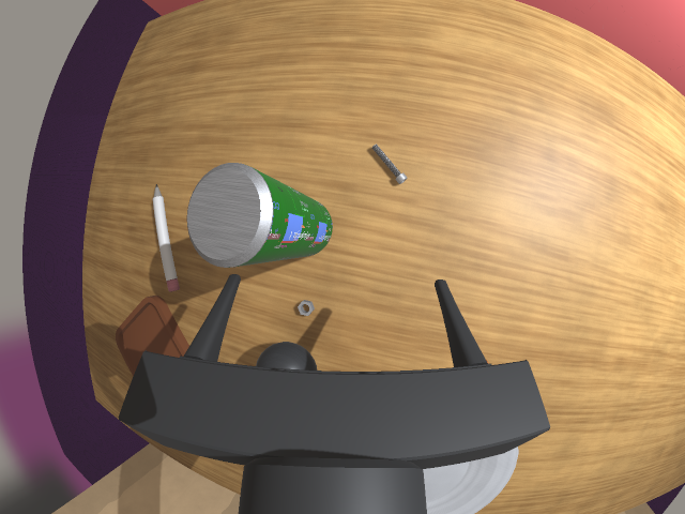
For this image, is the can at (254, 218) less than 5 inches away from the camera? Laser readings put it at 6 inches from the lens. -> No
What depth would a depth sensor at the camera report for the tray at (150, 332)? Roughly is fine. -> The z-distance from the camera to the tray at (150, 332) is 15 inches.
